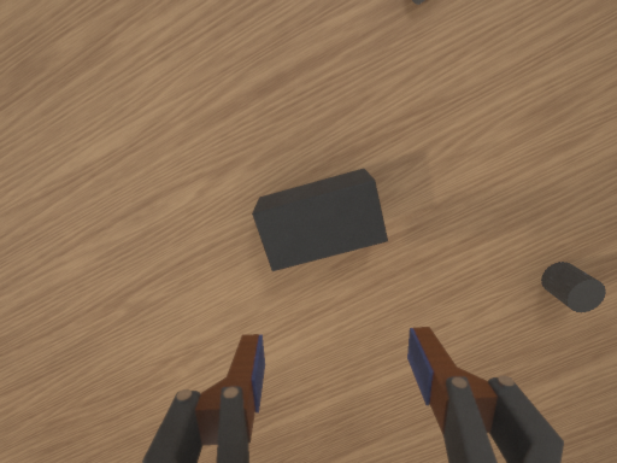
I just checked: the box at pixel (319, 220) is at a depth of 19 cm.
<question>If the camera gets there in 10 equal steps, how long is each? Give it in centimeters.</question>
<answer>1.9 cm</answer>
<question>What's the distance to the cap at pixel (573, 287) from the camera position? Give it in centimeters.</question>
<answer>21.9 cm</answer>
